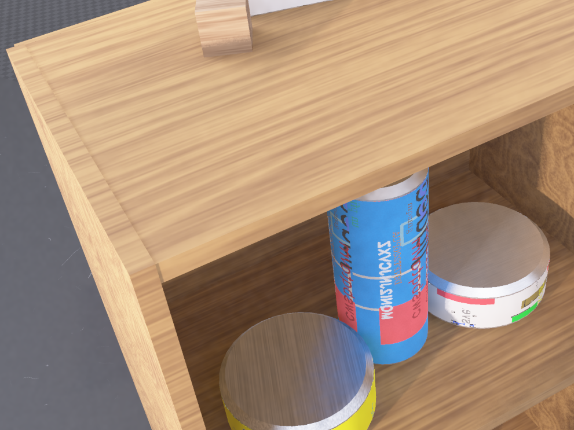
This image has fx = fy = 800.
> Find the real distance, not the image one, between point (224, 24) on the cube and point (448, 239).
Roughly 21.7 cm.
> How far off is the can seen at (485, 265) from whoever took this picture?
Roughly 47.5 cm.
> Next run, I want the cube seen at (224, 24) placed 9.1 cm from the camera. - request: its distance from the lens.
Roughly 34.9 cm.
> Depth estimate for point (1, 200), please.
Roughly 99.1 cm.
